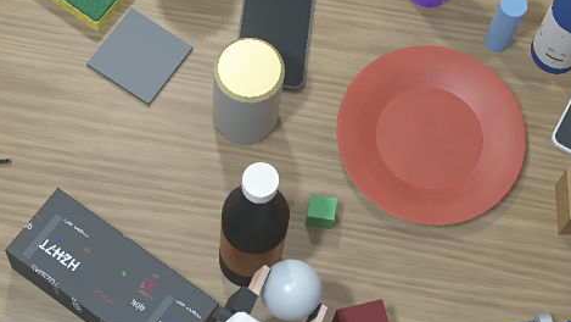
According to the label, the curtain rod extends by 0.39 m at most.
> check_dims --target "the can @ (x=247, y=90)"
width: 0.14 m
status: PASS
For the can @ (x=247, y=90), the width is 0.14 m.
